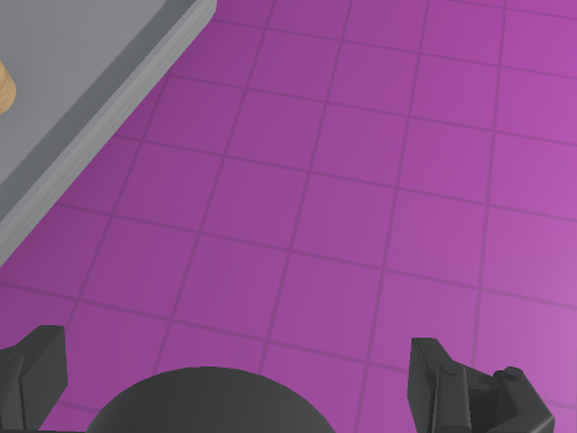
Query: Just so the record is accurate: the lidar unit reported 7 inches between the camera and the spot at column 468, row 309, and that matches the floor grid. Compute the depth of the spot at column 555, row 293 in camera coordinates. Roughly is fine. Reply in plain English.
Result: The camera is 7 inches from the spot at column 555, row 293.
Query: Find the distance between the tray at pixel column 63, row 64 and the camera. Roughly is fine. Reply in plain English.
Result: 9 inches.
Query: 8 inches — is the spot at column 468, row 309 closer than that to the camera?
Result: yes
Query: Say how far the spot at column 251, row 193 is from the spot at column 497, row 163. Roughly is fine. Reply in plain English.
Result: 3 inches
